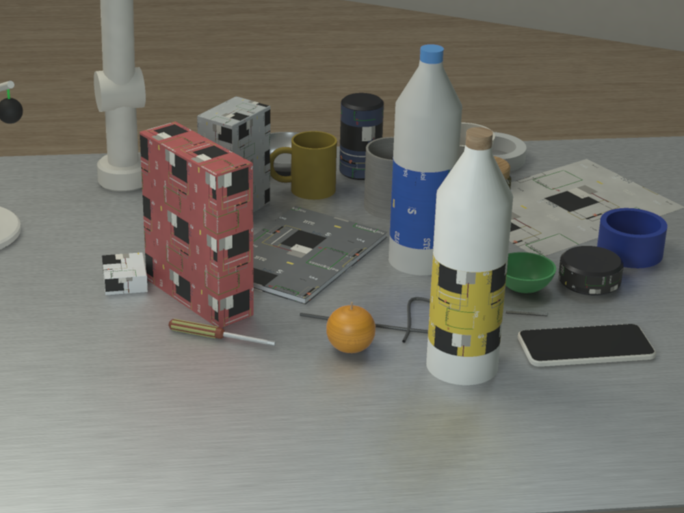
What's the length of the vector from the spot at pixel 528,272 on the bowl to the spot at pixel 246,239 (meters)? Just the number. 0.41
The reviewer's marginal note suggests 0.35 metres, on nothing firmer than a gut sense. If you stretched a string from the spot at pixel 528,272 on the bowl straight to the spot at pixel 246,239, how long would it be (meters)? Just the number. 0.41
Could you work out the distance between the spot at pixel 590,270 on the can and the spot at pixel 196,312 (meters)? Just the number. 0.53
